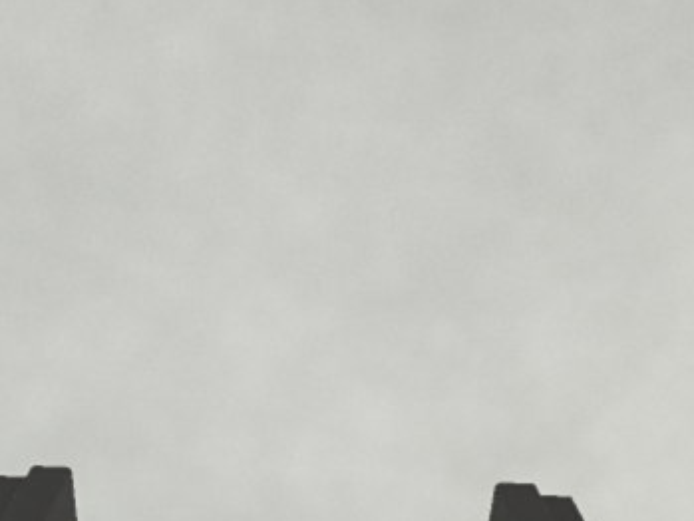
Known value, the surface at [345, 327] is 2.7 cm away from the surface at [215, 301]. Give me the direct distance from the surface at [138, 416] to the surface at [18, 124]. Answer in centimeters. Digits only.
6.4
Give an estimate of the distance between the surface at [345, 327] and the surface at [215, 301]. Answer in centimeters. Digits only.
2.7
